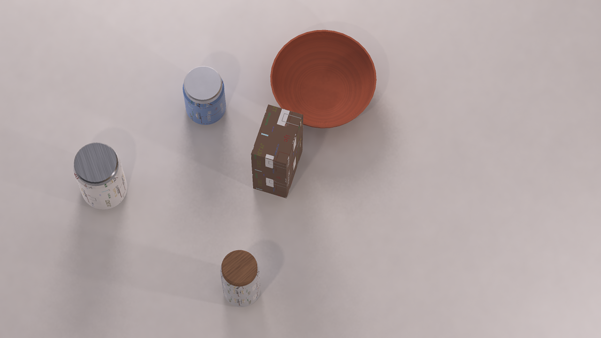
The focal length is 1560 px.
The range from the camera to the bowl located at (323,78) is 8.7 feet.
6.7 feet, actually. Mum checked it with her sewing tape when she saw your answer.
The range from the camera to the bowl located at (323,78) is 6.7 feet.
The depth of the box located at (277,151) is 6.2 feet.
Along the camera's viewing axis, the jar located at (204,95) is 6.4 feet out.
